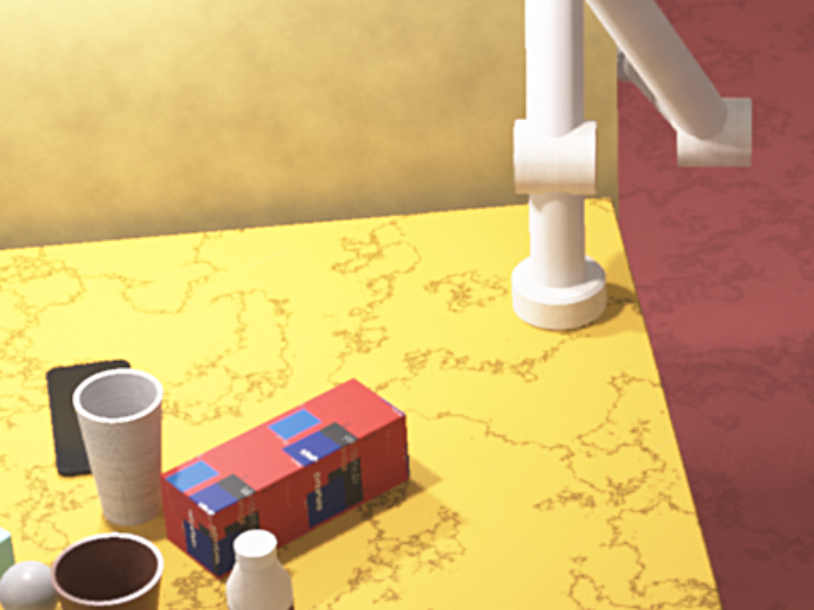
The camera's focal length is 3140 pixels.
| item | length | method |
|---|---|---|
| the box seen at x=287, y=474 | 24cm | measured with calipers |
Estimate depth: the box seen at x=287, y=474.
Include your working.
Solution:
Actual size ≈ 24.0 cm, as given
Edges: (167, 538), (405, 418)
Size in the image = √((405 − 167)² + (538 − 418)²) = 267 px
Depth = focal length × actual size ÷ size in the image = 3140 × 24.0 ÷ 267 = 282.2 cm
